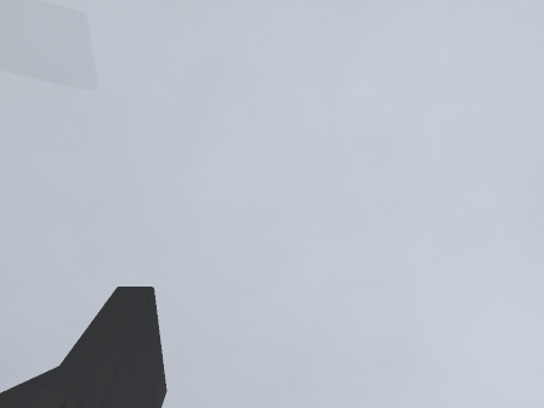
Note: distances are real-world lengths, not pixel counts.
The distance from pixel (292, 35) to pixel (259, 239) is 0.076 m.
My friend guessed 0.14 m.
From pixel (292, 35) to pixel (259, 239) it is 0.076 m.
